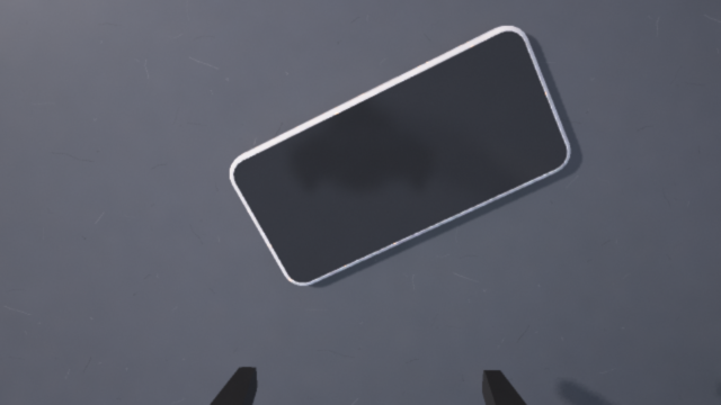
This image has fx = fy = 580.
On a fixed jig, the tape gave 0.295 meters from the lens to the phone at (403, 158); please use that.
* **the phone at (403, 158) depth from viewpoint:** 0.295 meters
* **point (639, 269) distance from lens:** 0.323 meters
